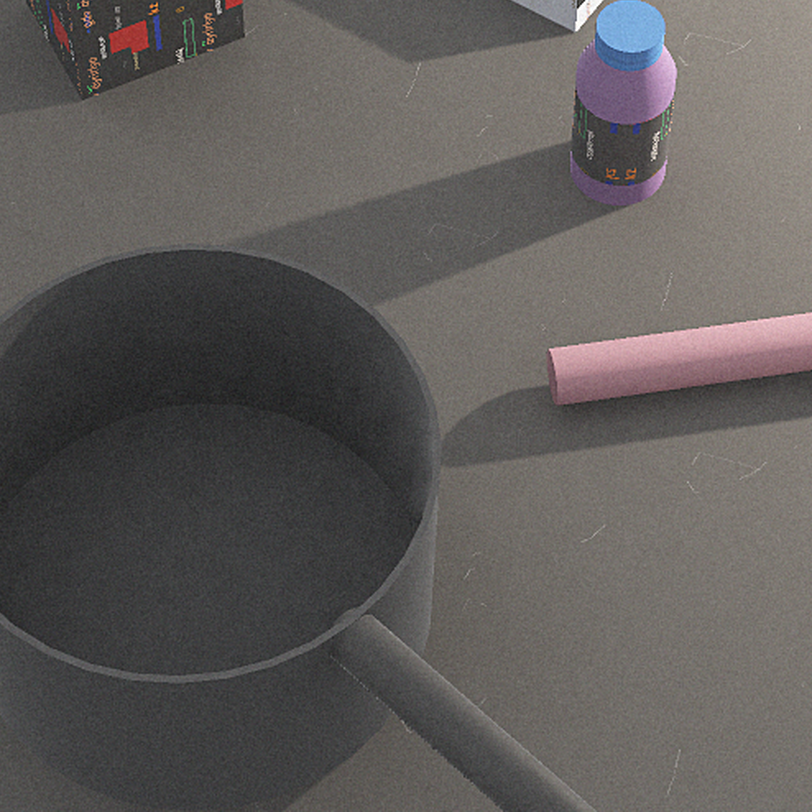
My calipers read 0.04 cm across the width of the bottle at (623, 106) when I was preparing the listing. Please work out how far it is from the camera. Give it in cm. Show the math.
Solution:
0.04 cm can't be right, so I'll go by the picture.
Actual size ≈ 4.3 cm
Endpoints: (574, 98), (671, 106)
Size in the image = √((671 - 574)² + (106 - 98)²) = 97 px
Focal length ≈ 2990 px
Depth = focal length · actual size / size in the image = 2990 · 4.3 / 97 = 132.5 cm
